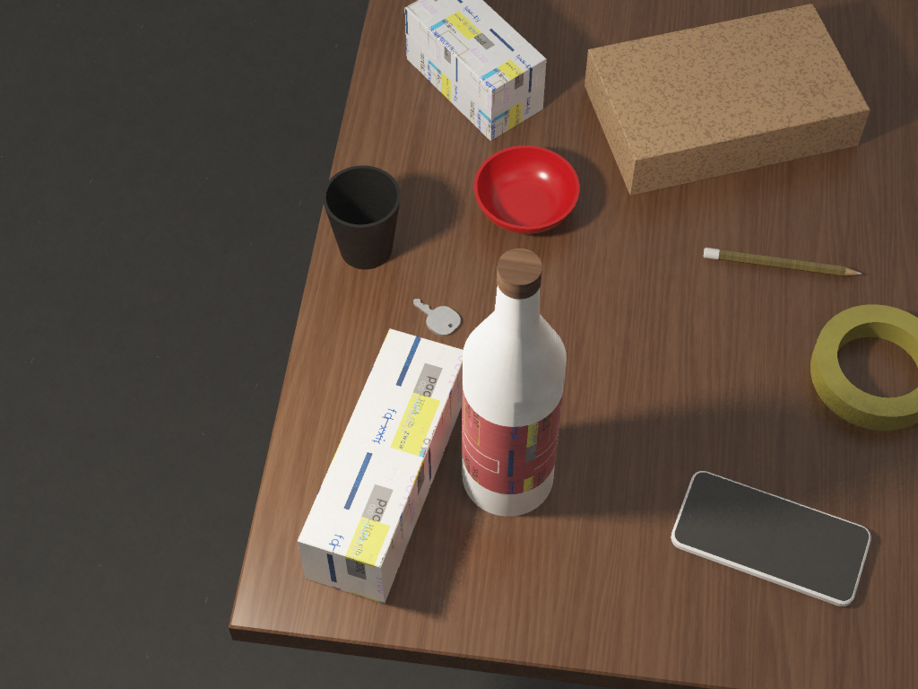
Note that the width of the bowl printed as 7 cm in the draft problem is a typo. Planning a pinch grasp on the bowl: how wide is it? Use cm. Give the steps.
Depth ≈ 141.9 cm
Endpoints: (474, 189), (578, 189)
Apparent span = 578 - 474 = 104 px
Focal length ≈ 1540 px
Actual span = depth · apparent span / focal length = 141.9 · 104 / 1540 = 9.6 cm
